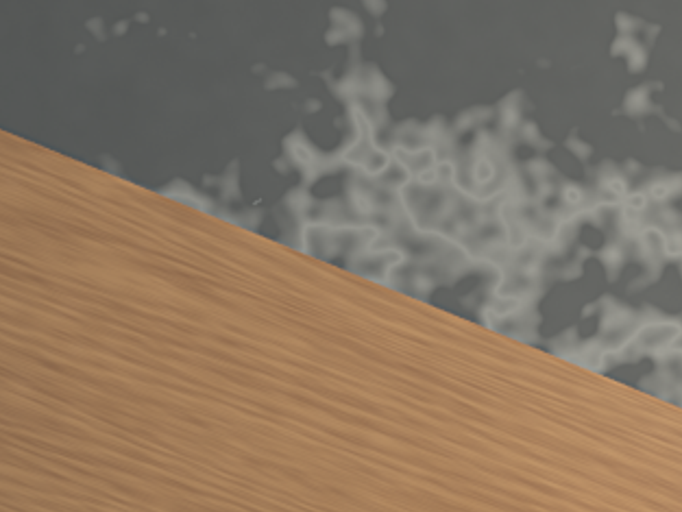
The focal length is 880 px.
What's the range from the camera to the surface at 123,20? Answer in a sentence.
The range from the camera to the surface at 123,20 is 24.9 cm.
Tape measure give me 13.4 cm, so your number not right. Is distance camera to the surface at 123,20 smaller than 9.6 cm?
no
